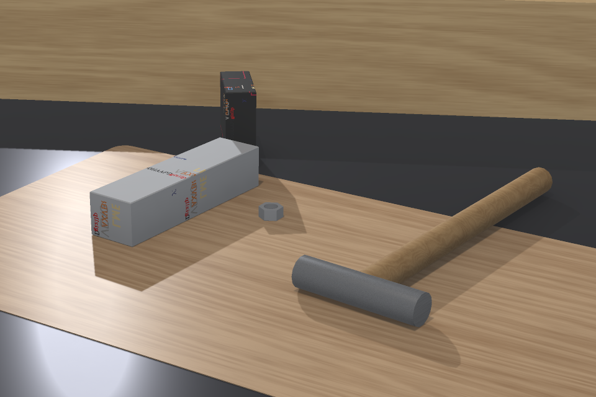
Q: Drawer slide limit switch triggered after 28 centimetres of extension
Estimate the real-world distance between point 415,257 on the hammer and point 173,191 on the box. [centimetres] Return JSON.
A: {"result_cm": 22.7}
